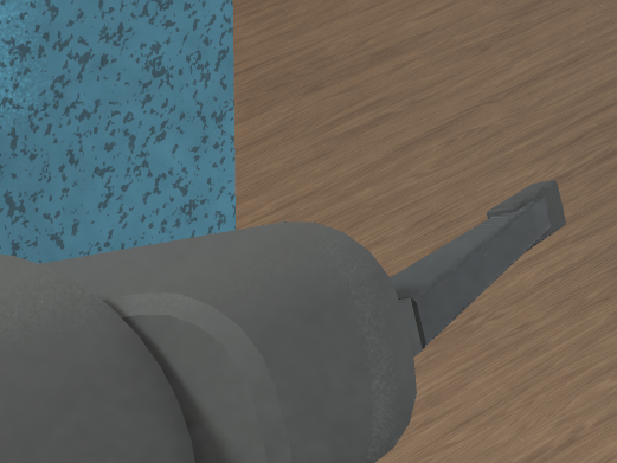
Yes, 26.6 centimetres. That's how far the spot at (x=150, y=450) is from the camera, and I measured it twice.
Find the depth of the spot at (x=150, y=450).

26.6 centimetres.

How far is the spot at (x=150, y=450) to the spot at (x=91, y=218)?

20.3 centimetres.

